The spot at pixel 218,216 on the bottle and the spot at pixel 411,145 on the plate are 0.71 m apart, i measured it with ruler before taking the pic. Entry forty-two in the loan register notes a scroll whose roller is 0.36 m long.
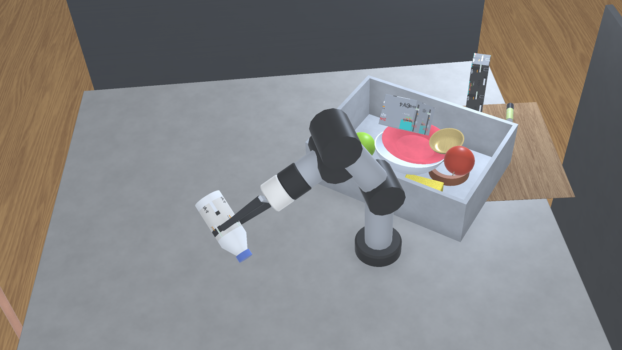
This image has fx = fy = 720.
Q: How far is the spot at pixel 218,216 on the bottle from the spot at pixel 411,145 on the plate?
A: 0.71 m.
